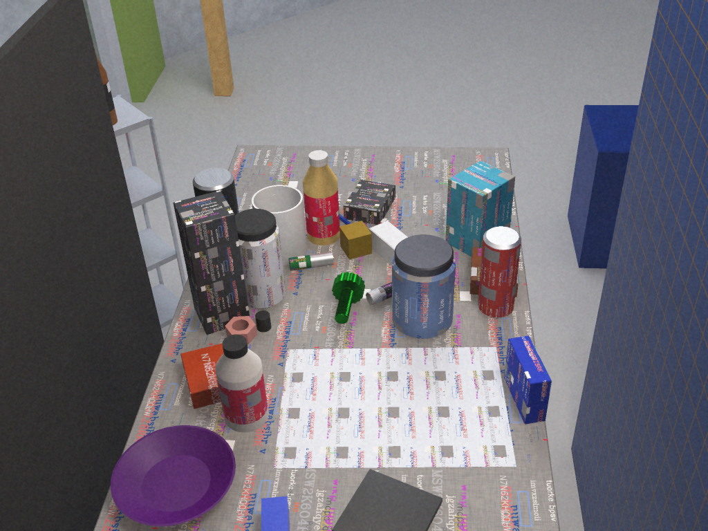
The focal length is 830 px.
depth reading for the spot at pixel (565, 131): 345.4 centimetres
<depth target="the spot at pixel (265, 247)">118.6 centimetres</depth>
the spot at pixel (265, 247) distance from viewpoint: 118.6 centimetres
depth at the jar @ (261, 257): 119.3 centimetres
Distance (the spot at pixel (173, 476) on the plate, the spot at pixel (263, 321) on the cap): 27.4 centimetres
